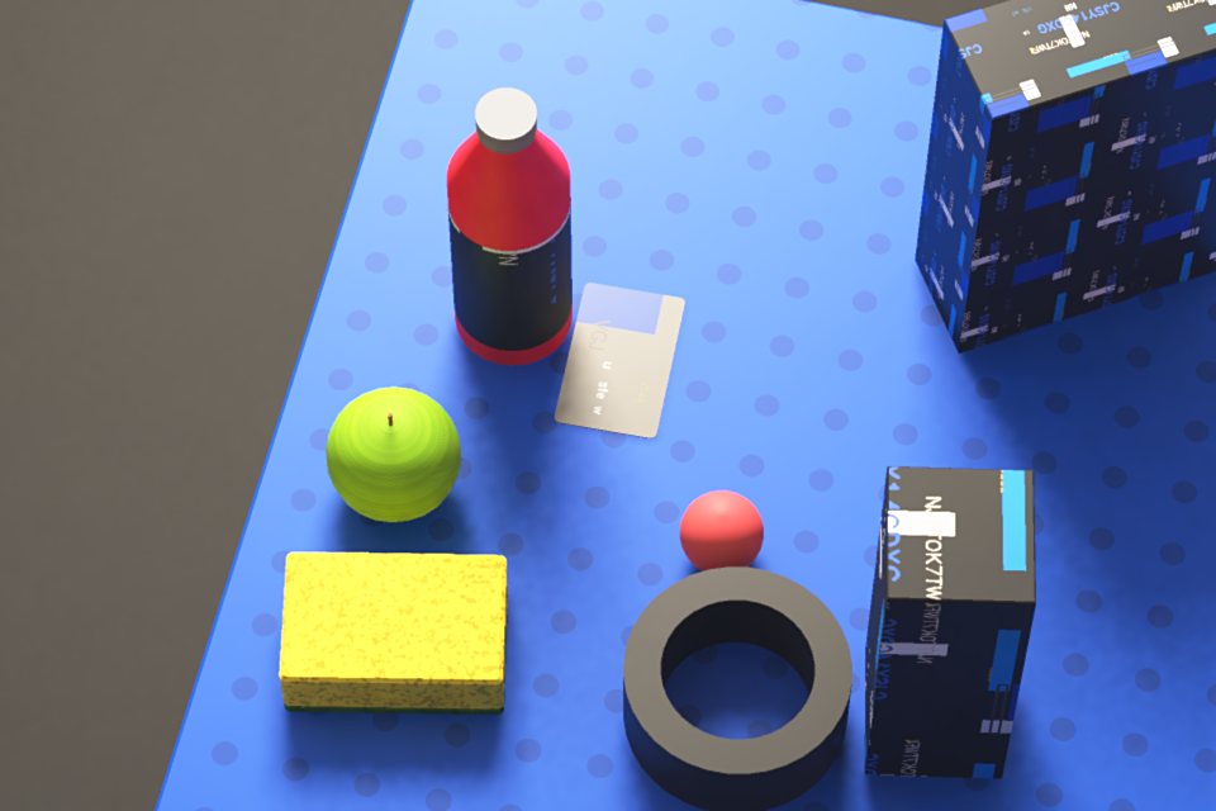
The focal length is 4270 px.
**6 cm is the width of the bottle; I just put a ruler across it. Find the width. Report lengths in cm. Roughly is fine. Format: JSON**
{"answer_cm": 6}

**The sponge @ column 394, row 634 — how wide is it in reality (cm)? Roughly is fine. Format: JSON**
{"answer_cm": 11}

